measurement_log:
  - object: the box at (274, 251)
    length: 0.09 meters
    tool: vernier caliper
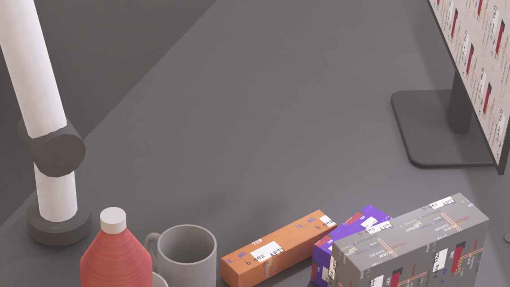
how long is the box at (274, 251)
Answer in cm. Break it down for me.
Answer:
Actual size ≈ 9.0 cm (from the question)
Answer: 9.0 cm
